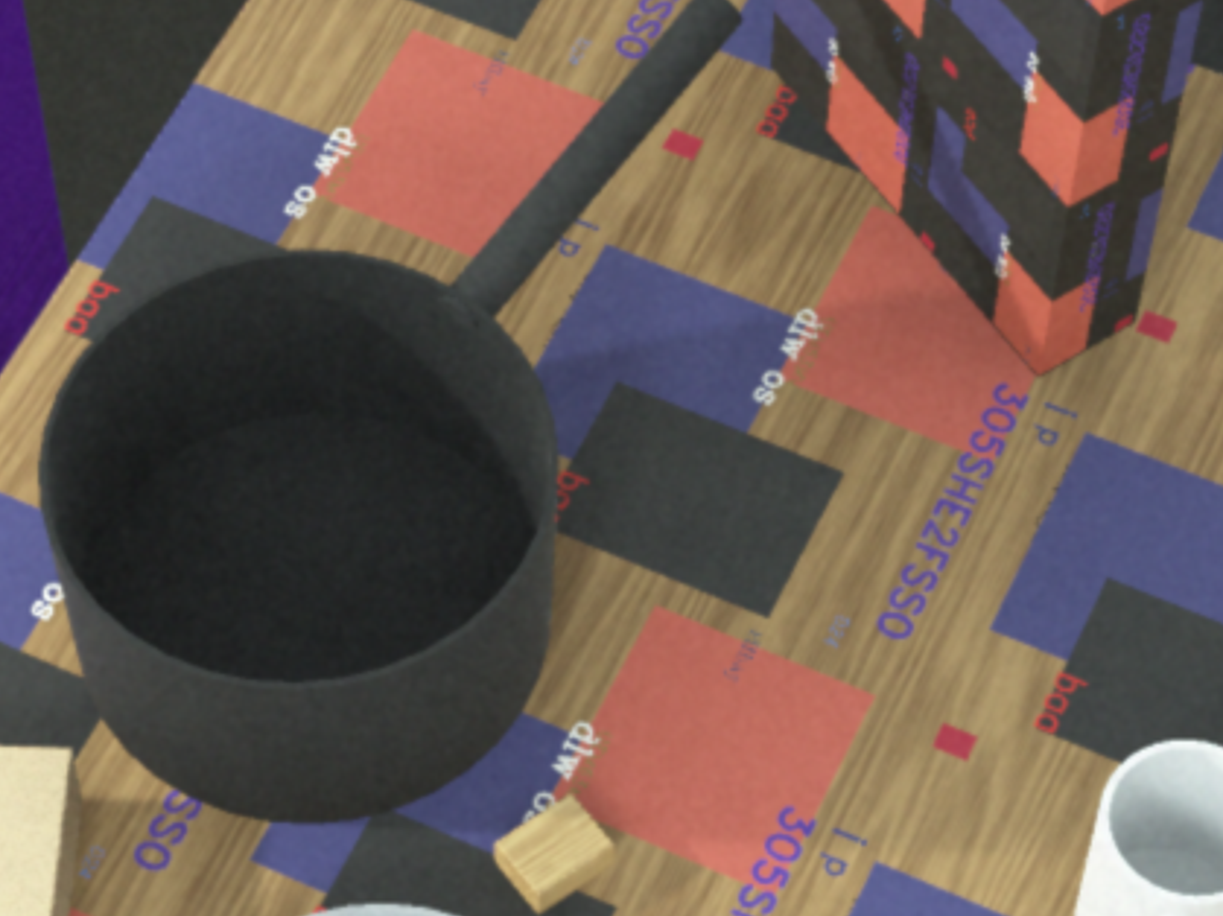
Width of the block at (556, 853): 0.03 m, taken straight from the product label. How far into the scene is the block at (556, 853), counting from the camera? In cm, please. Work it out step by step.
Actual size ≈ 3.0 cm, as given
Endpoints: (515, 879), (597, 823)
Size in pixels = sqrt((597 - 515)^2 + (879 - 823)^2) = 99 px
Focal length ≈ 4190 px
Depth = focal length * actual size / size in pixels = 4190 * 3.0 / 99 = 127.0 cm
